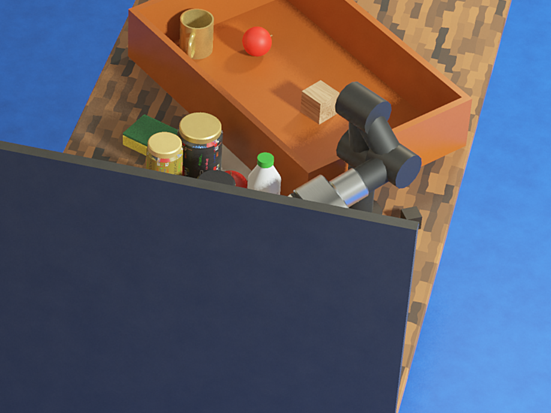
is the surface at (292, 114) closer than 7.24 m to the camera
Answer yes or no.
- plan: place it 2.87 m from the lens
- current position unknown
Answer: Yes.
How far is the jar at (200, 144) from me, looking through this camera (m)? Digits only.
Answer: 4.5
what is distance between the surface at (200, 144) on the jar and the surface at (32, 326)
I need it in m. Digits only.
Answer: 0.61
